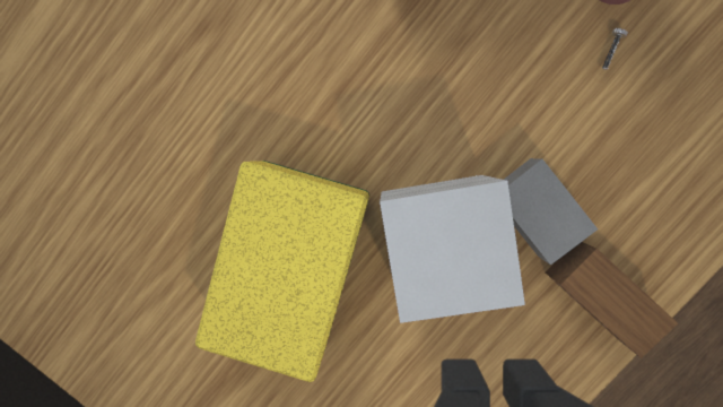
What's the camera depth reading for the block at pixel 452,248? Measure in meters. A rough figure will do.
0.21
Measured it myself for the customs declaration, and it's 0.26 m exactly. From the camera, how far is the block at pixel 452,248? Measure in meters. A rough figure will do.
0.26
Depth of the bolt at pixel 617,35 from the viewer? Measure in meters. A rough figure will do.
0.3
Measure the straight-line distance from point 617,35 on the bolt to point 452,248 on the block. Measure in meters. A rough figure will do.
0.18
